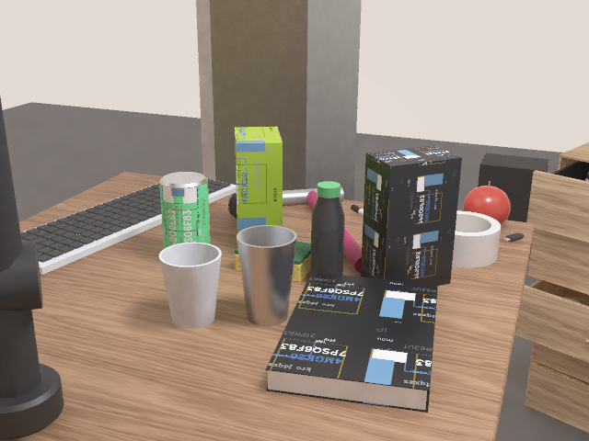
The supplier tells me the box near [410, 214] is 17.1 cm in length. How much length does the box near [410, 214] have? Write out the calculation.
Real size = 17.1 cm (given)
There's nothing to calculate: the length is 17.1 cm.
